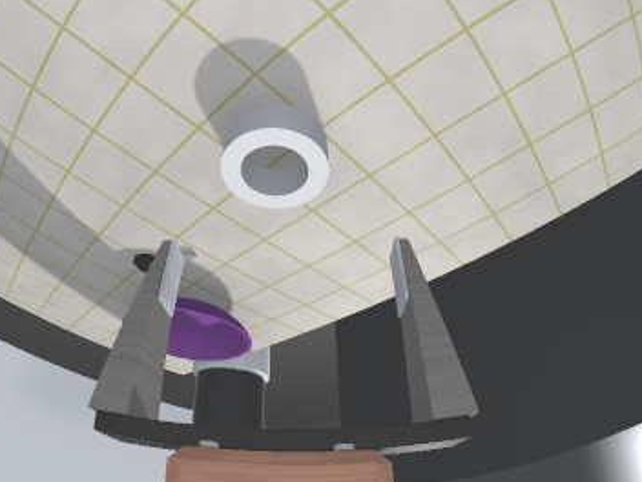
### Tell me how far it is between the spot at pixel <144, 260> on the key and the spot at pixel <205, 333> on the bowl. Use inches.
The distance from the spot at pixel <144, 260> on the key to the spot at pixel <205, 333> on the bowl is 4.8 inches.

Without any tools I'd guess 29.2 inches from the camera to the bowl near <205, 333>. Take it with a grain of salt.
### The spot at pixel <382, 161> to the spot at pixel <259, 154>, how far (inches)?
The spot at pixel <382, 161> and the spot at pixel <259, 154> are 2.5 inches apart.

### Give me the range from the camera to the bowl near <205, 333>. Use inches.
The camera depth at the bowl near <205, 333> is 14 inches.

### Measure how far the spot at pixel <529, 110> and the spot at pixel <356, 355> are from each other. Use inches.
In the real scene, the spot at pixel <529, 110> and the spot at pixel <356, 355> are separated by 25.6 inches, point to point.

